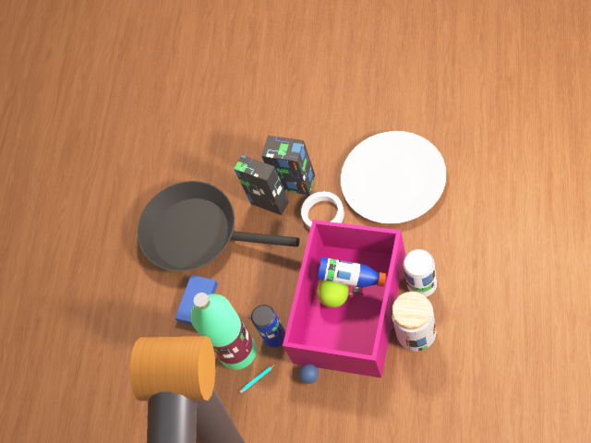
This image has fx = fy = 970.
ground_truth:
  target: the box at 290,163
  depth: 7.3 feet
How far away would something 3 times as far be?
21.9 feet.

